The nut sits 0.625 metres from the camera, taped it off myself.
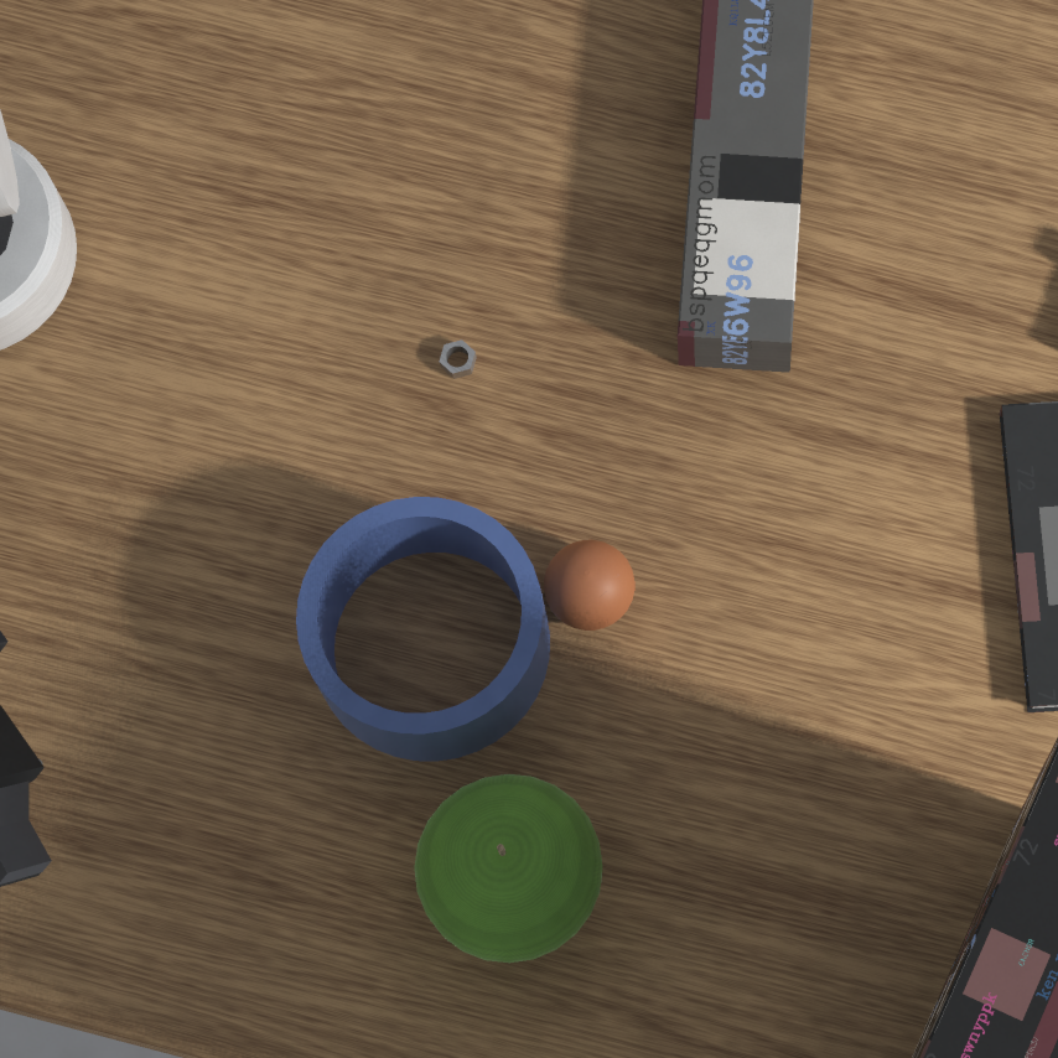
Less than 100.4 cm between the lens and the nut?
Yes.
